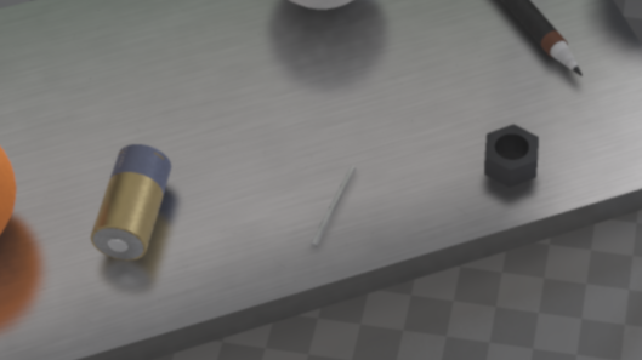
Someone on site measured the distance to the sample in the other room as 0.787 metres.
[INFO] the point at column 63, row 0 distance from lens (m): 0.849
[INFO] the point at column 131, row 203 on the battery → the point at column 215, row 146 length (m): 0.069
